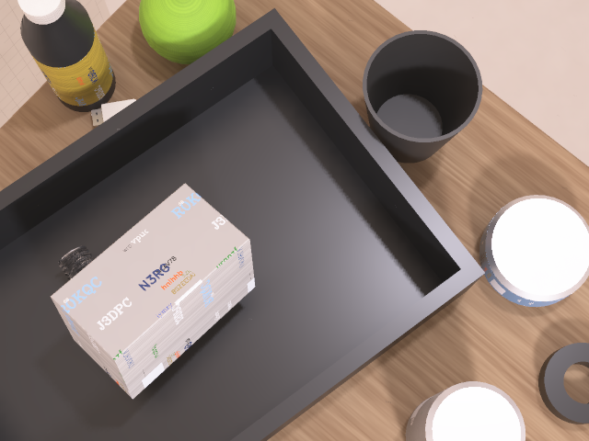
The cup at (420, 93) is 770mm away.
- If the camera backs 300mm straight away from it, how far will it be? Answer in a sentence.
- Going by the figure you gave, it's 1070mm.
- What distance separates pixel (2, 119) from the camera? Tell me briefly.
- 1453mm.
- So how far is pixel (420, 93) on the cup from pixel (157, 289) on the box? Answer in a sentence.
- It comes to 275mm.
